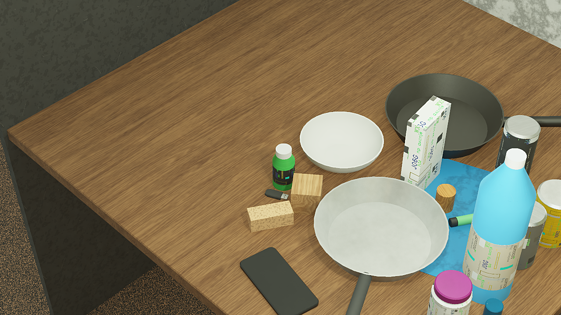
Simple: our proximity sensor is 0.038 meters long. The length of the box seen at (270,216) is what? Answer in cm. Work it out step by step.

Distance from the camera ≈ 167.4 cm
Edges: (247, 220), (293, 212)
Apparent size = sqrt((293 - 247)^2 + (220 - 212)^2) = 47 px
Focal length ≈ 920 px
Physical size = distance from the camera * apparent size / focal length = 167.4 * 47 / 920 = 8.6 cm
